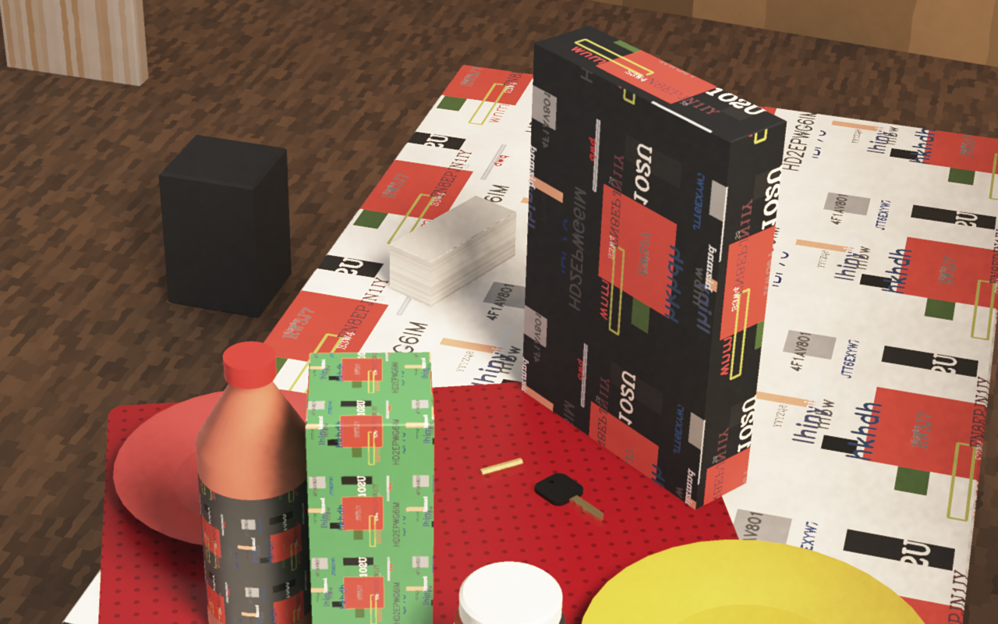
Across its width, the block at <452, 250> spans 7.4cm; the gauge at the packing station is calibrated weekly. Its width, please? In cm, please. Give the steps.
Physical size = 7.4 cm, as given
There's nothing to calculate: the width is 7.4 cm.
